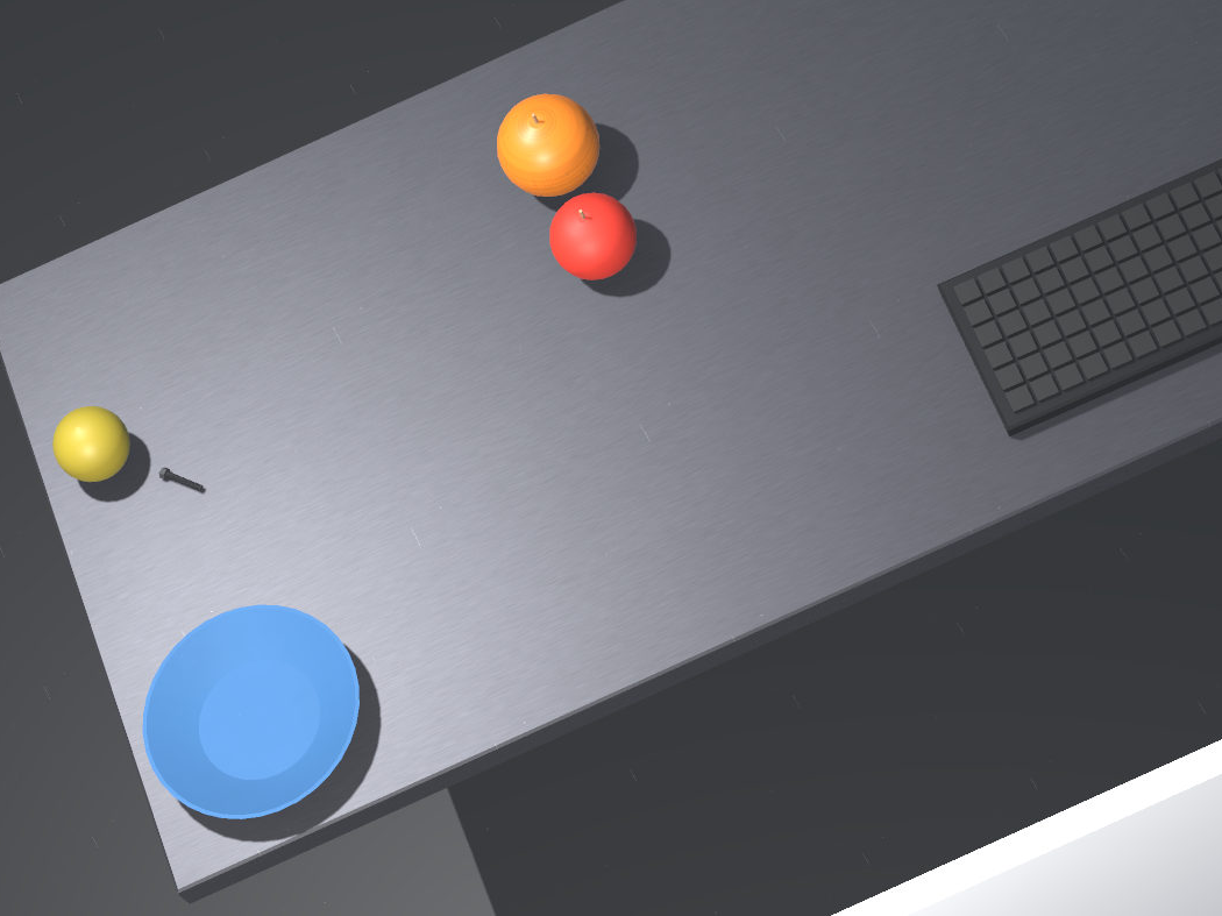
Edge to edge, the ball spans 6 centimetres.
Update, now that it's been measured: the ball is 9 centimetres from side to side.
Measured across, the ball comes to 9 centimetres.
